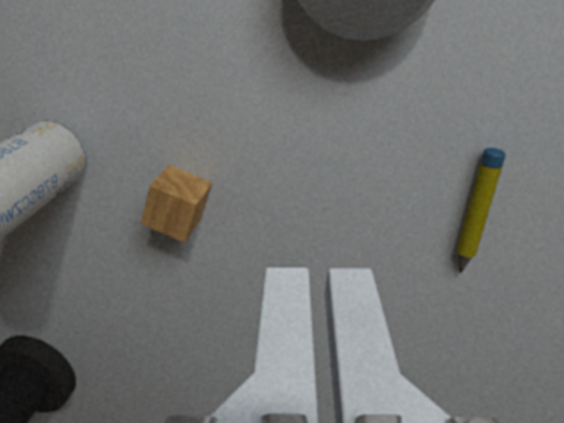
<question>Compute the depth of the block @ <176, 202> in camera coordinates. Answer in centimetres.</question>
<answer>Roughly 36.4 cm</answer>
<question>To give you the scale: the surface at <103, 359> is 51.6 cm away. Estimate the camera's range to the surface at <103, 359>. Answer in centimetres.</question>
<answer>51.6 cm</answer>
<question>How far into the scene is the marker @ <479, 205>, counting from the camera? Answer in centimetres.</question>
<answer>Roughly 34.5 cm</answer>
